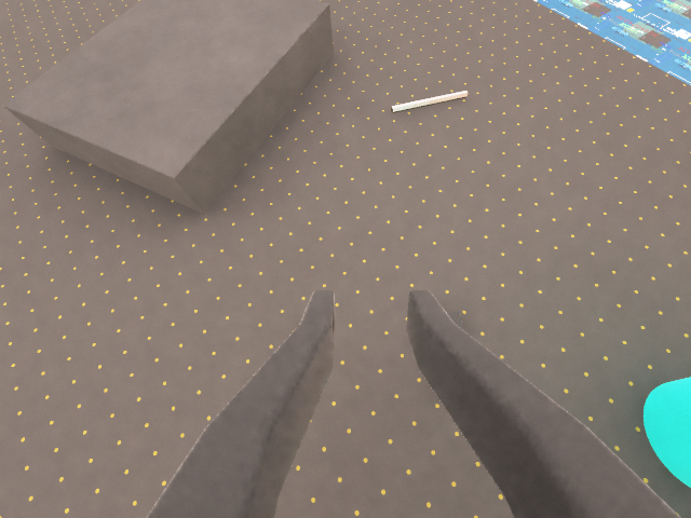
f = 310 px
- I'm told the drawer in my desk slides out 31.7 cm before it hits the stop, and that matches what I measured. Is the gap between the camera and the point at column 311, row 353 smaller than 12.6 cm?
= yes
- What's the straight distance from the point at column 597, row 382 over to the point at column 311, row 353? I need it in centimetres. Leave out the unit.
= 19.2
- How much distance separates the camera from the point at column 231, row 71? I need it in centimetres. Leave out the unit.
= 25.6
